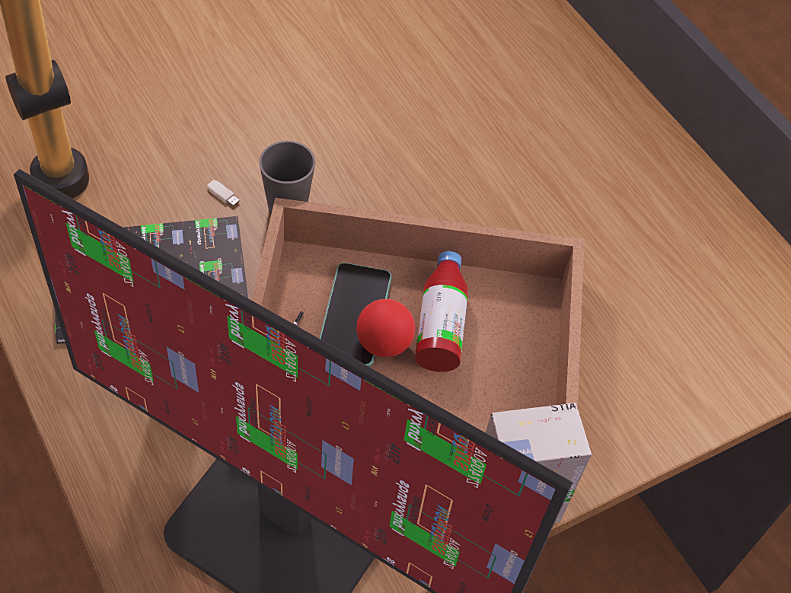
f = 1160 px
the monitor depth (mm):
1099
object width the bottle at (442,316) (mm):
55
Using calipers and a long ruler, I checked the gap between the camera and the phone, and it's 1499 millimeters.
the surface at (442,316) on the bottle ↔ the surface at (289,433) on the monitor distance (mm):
397
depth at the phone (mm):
1499
